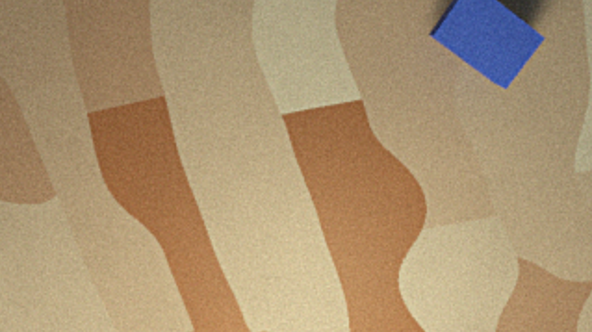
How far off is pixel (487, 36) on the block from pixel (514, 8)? The straight-line distance between pixel (487, 36) on the block and pixel (514, 8) is 4.3 cm.
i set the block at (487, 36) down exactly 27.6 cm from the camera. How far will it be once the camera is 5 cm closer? Going by the figure you gave, it's 22.6 cm.
